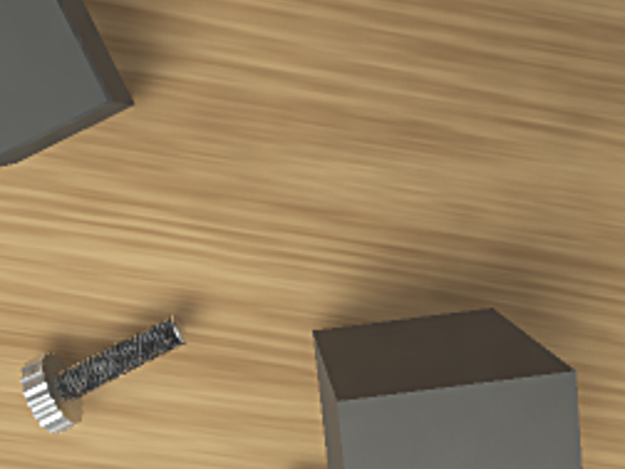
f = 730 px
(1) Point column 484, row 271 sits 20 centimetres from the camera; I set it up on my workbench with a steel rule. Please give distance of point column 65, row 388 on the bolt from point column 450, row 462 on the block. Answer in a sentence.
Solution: I get 9.4 centimetres.
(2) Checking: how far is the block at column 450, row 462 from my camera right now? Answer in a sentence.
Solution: The camera is 15.4 centimetres from the block at column 450, row 462.
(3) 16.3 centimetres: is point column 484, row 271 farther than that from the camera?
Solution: yes
